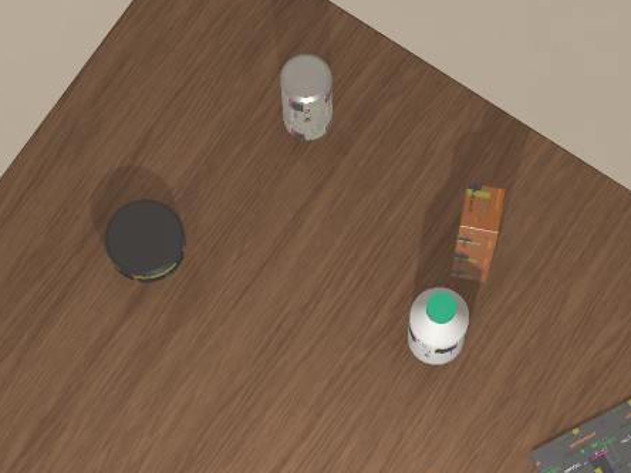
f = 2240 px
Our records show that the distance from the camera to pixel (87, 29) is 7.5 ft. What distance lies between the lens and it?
7.5 ft

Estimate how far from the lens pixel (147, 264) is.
5.6 ft

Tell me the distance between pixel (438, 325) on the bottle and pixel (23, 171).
1.2 ft

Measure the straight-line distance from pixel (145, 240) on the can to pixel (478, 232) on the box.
0.9 ft

